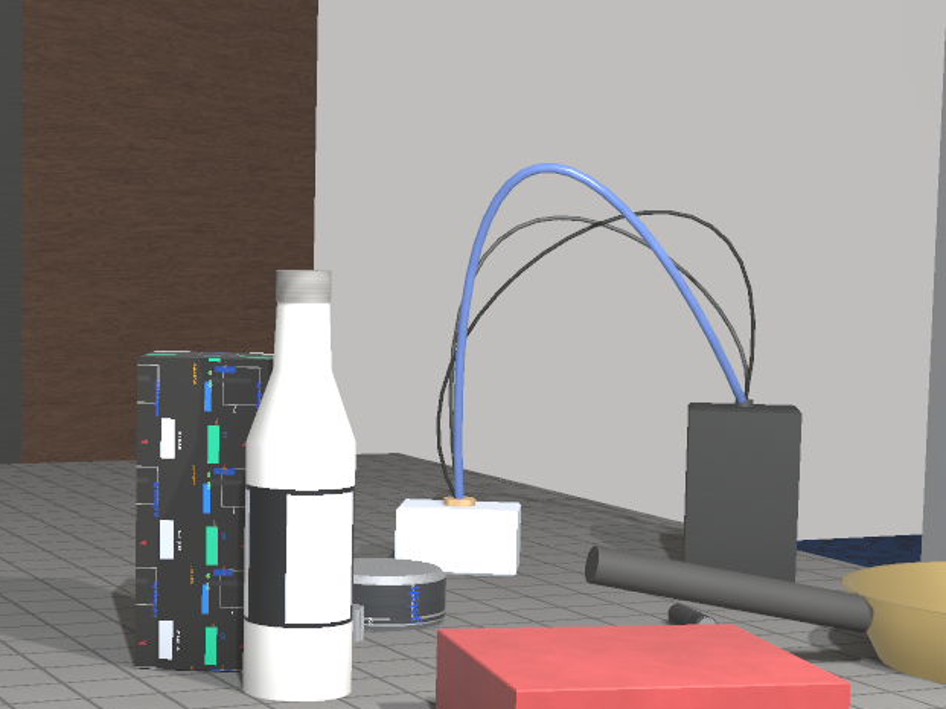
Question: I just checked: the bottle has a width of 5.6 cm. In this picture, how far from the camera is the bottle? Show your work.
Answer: True size ≈ 5.6 cm (from the question)
Endpoints: (245, 484), (353, 486)
Size in pixels = √((353 − 245)² + (486 − 484)²) = 108 px
Focal length ≈ 2260 px
Depth = focal length × true size / size in pixels = 2260 × 5.6 / 108 = 117.2 cm
